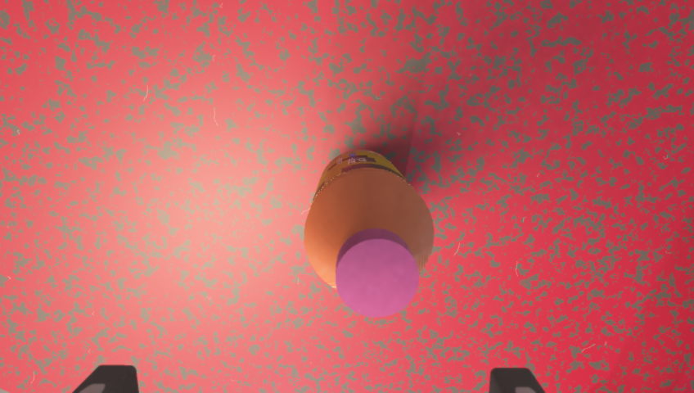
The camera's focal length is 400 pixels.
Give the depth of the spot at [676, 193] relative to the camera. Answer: 30.1 centimetres
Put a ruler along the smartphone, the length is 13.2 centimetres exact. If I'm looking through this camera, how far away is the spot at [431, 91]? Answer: 28.5 centimetres
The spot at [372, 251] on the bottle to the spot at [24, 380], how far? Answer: 35.7 centimetres
